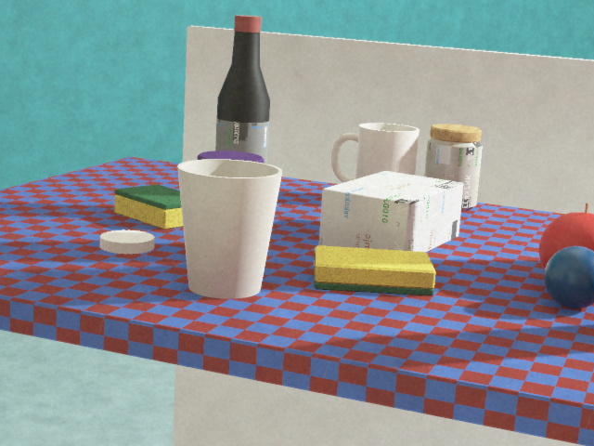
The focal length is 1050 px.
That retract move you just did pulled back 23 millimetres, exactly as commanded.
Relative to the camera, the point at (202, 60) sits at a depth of 1724 millimetres.
